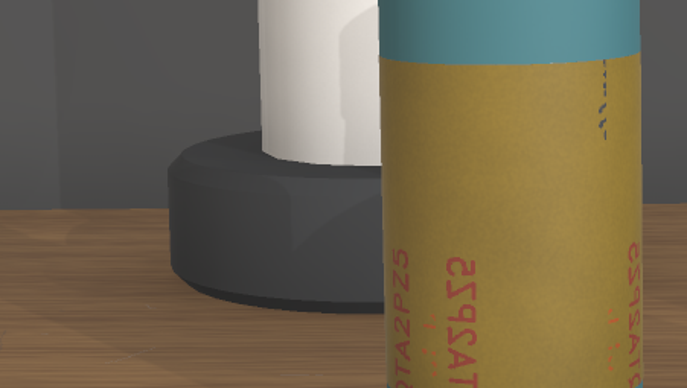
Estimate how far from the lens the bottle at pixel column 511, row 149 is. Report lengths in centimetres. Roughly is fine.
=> It's roughly 39 cm from the lens.
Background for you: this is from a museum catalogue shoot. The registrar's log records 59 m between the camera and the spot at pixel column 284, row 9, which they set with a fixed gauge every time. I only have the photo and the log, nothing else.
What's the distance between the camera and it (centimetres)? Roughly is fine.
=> I think there's been a mix-up: it looks like 59 cm, not 59 m.
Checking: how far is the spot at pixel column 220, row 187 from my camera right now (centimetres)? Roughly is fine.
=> 57 cm from the camera.
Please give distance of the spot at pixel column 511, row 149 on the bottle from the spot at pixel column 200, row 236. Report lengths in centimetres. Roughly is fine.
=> Roughly 20 cm.
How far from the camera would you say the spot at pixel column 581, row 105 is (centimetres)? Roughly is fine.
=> Depth: 40 cm.
